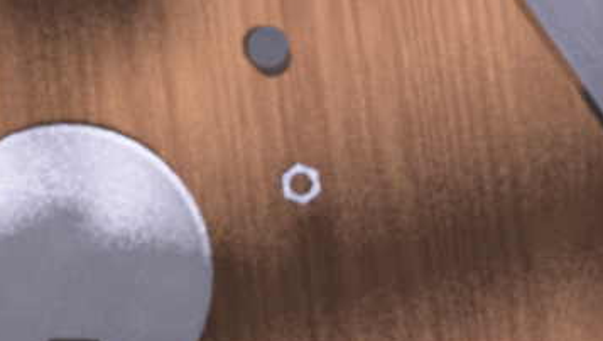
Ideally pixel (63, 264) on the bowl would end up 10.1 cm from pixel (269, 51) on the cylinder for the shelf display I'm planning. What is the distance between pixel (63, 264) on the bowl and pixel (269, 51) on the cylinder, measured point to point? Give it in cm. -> about 13.7 cm
